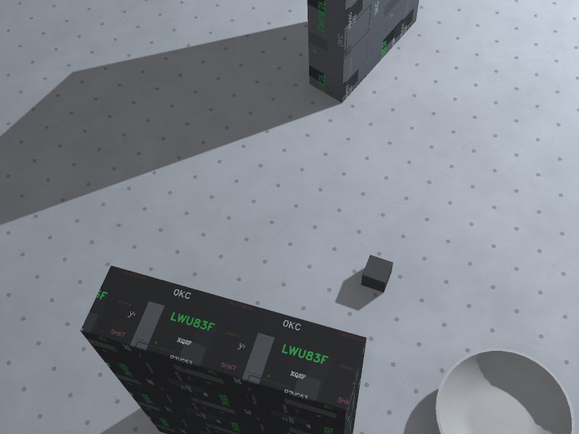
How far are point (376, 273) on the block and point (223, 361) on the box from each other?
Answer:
approx 14.5 in
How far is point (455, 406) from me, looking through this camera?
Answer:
About 32.2 in.
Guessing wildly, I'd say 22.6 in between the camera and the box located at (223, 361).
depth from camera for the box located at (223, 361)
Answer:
Estimated at 21.3 in.
